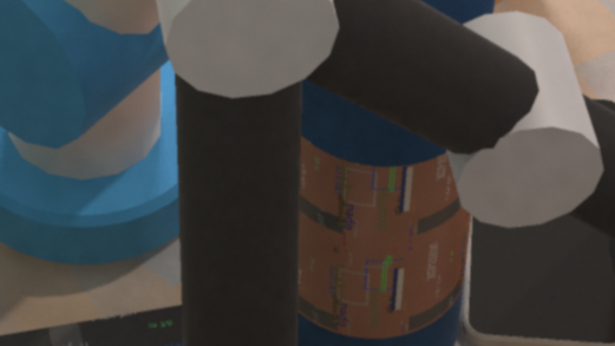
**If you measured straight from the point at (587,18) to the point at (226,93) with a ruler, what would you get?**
~598 millimetres

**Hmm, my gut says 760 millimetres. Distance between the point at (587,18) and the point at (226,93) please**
~598 millimetres

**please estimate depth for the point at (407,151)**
~1240 millimetres

